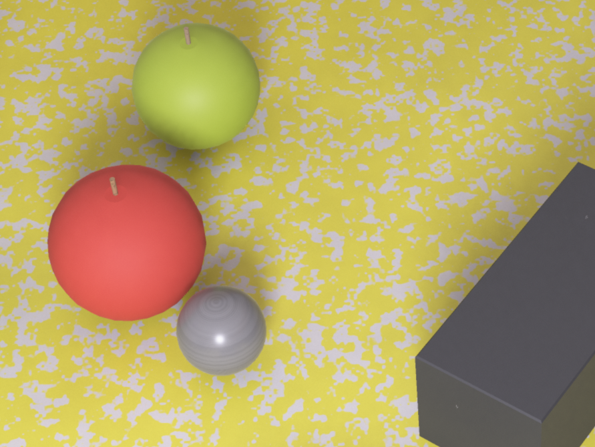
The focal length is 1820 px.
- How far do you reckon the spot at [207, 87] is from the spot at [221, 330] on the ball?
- approx. 0.147 metres
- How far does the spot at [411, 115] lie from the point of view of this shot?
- approx. 0.978 metres
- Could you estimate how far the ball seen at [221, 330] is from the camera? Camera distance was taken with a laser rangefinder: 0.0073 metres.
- Roughly 0.843 metres. The 0.0073 metres figure must have the wrong number or unit.
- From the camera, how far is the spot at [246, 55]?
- approx. 0.949 metres
